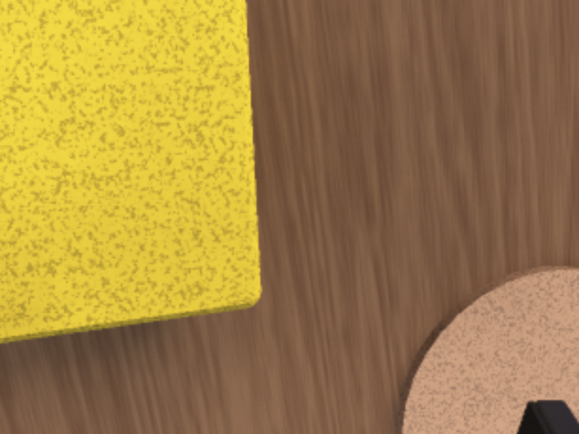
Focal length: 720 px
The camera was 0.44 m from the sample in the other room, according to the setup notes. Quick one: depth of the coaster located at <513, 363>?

0.228 m.

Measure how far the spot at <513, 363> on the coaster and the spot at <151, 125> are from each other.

0.141 m.

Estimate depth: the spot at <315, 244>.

0.203 m.

